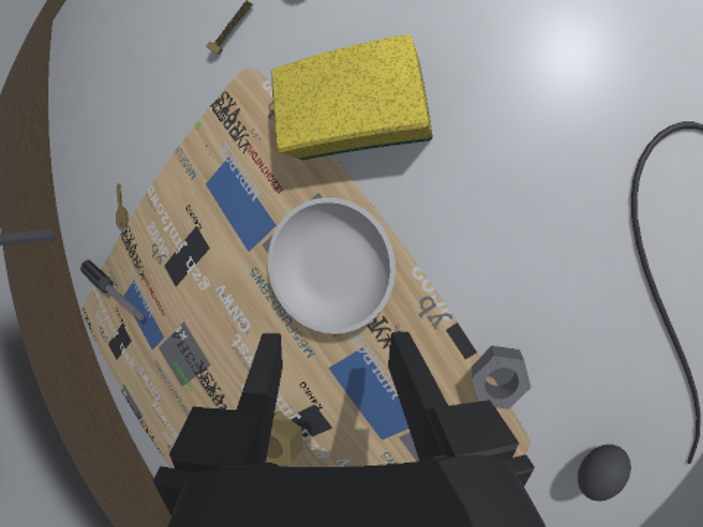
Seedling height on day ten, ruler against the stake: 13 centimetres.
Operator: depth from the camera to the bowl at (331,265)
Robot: 20.6 centimetres
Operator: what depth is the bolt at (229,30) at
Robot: 20.6 centimetres
